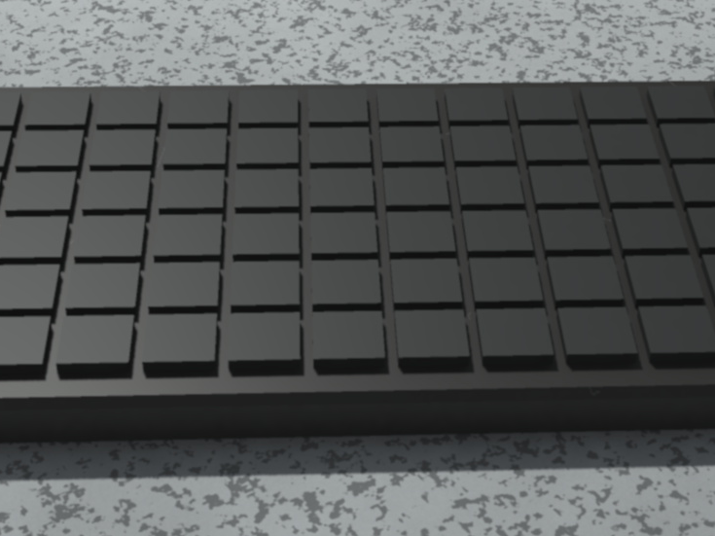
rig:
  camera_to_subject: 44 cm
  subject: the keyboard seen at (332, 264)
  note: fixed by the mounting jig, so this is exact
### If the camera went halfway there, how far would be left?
22 cm

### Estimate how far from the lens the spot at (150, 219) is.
46.1 cm

